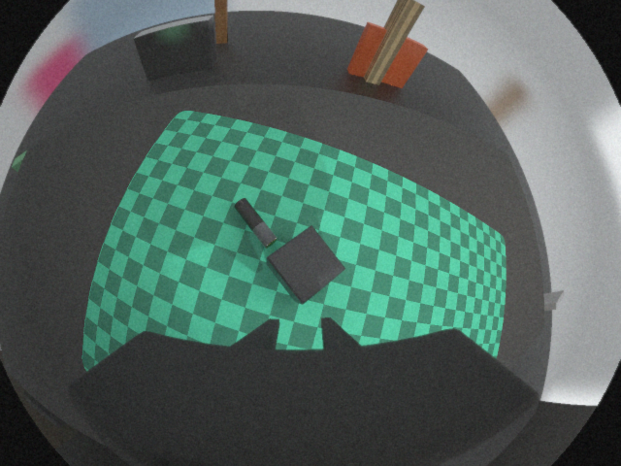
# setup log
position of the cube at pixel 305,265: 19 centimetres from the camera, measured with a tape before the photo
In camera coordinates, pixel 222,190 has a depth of 25 centimetres.
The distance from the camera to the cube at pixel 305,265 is 19 centimetres.
